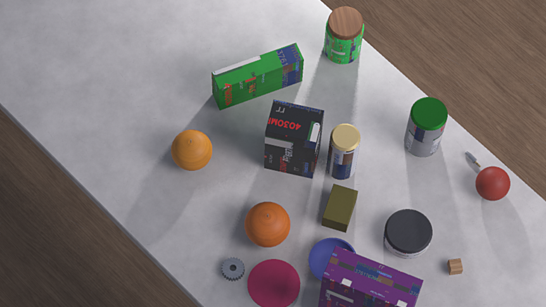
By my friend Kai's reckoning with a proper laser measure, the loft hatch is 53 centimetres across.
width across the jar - 7 centimetres
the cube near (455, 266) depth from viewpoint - 258 centimetres
